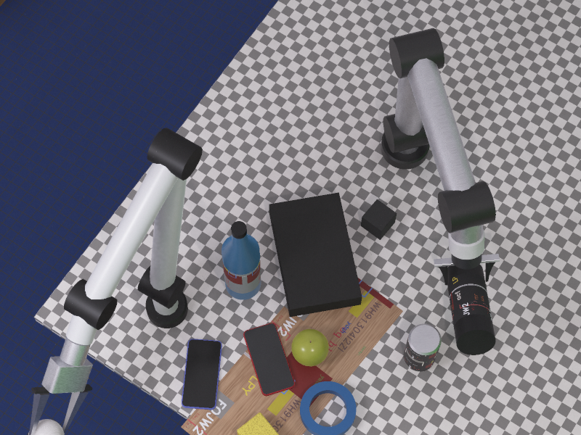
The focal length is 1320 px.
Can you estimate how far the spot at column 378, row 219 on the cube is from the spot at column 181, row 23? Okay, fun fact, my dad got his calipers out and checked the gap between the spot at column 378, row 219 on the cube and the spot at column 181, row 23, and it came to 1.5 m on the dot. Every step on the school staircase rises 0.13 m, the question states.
1.5 m
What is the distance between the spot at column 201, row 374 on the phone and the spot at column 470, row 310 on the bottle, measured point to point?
0.57 m
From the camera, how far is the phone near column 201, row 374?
2.7 m
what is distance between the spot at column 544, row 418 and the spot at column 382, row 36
0.95 m
